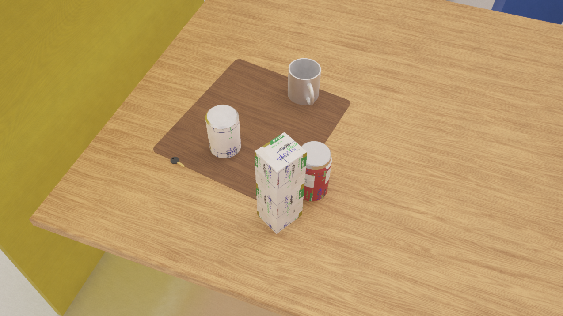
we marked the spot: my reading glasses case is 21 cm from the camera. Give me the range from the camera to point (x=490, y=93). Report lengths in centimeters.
Roughly 131.8 cm.
